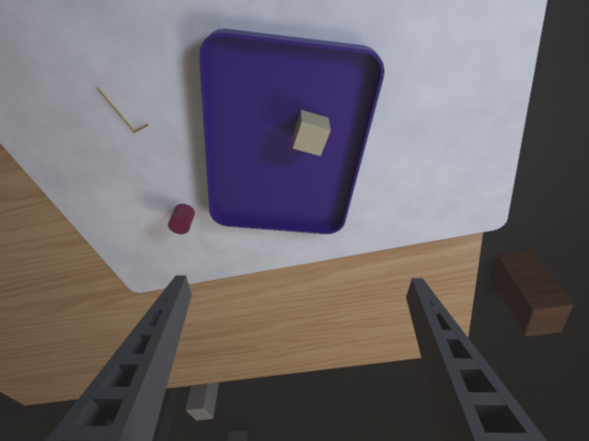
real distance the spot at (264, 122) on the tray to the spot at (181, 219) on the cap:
15.2 cm
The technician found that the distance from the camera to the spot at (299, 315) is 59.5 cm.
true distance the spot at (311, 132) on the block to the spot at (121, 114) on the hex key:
20.1 cm
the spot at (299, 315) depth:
59.5 cm
